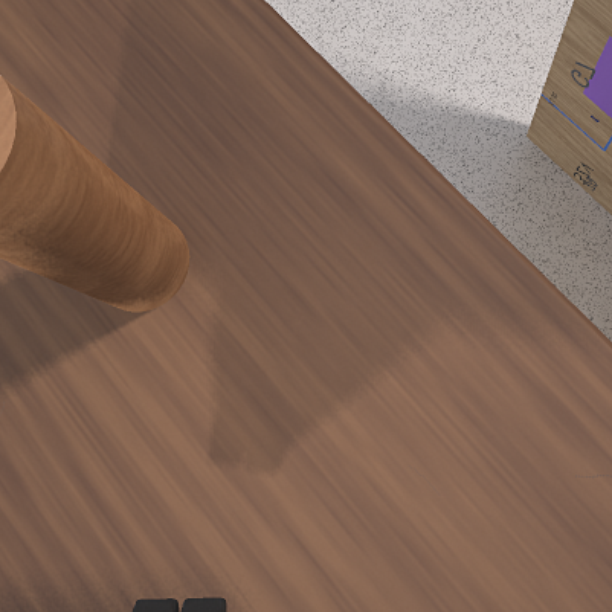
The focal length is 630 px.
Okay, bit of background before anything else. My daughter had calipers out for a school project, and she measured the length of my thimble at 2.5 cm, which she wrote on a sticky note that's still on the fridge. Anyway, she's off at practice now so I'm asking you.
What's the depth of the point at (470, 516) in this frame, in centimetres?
16.8 cm
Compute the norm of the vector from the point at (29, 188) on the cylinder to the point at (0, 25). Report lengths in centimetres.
14.2 cm
